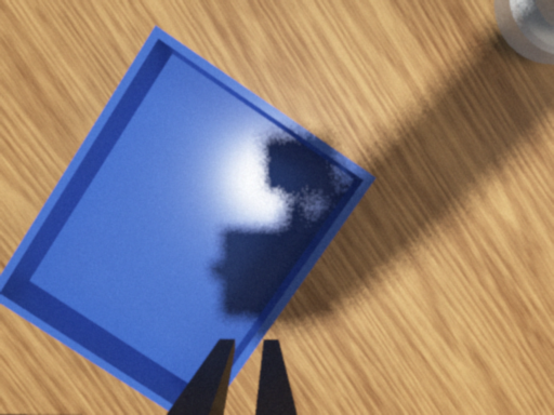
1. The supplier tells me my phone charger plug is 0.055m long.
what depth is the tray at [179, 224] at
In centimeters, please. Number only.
27.6
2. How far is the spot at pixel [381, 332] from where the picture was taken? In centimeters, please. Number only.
28.5
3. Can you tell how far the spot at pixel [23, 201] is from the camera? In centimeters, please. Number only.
27.9
